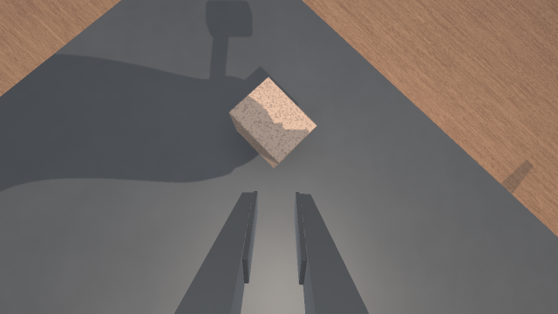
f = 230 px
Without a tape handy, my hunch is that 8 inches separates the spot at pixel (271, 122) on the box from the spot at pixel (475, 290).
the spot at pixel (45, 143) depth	10 inches.
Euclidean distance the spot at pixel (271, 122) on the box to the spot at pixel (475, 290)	13 inches.
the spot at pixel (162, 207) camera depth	10 inches.
